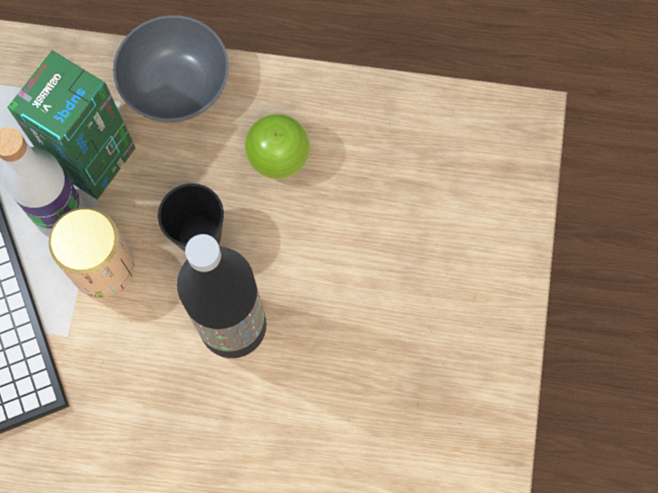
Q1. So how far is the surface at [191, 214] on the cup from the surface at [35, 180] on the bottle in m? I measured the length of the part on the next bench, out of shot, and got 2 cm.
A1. 0.21 metres

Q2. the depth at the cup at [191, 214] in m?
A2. 1.39 metres

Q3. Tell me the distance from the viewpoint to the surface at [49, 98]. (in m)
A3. 1.25 metres

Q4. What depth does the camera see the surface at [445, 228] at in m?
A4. 1.4 metres

